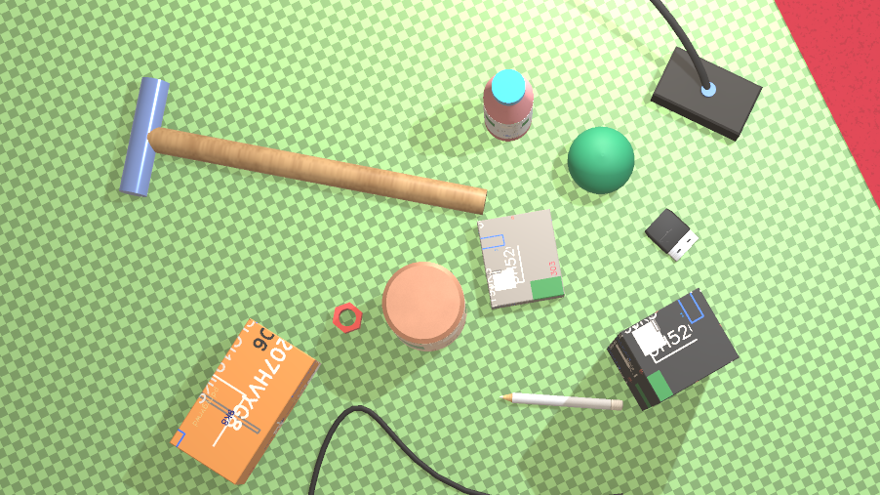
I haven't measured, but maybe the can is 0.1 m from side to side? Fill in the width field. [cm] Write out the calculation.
Distance ≈ 167.0 cm
Endpoints: (382, 306), (465, 306)
Span in the image = 465 - 382 = 83 px
Focal length ≈ 1870 px
Physical span = distance × span in the image / focal length = 167.0 × 83 / 1870 = 7.4 cm
